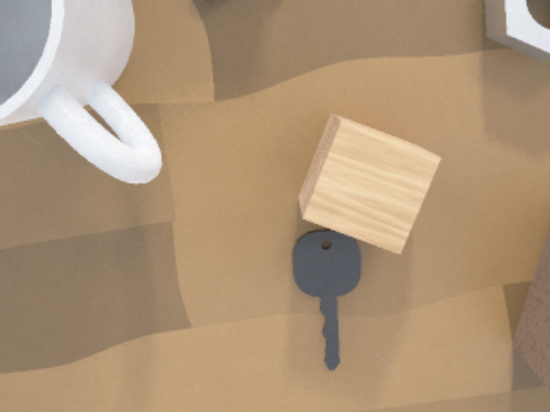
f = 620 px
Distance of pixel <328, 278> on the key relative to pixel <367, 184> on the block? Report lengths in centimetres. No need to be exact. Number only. 5
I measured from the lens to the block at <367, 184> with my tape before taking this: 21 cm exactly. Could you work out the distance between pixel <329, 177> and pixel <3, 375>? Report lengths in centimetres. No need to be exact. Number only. 16
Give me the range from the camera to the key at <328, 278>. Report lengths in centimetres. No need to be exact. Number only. 25
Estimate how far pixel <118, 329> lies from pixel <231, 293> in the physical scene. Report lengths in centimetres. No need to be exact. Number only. 5
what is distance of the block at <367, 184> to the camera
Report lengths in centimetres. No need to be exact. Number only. 21
